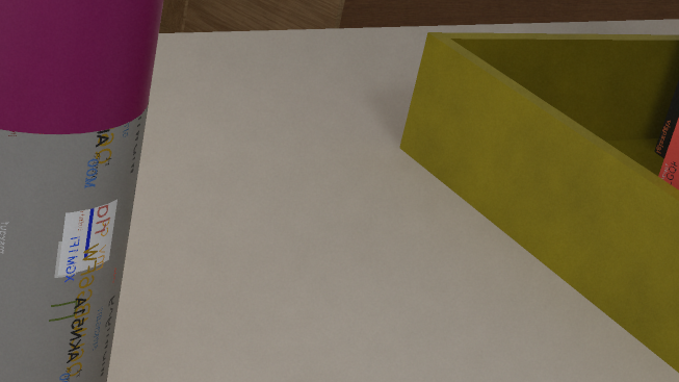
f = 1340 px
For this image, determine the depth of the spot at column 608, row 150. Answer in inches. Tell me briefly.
Depth: 26.6 inches.
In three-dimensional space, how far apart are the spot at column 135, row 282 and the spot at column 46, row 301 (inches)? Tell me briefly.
8.3 inches or so.
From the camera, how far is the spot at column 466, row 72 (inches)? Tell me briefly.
30.1 inches.
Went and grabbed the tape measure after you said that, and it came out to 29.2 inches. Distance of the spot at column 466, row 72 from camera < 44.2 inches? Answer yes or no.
Yes.
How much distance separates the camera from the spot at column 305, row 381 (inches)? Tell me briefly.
The camera is 21.6 inches from the spot at column 305, row 381.
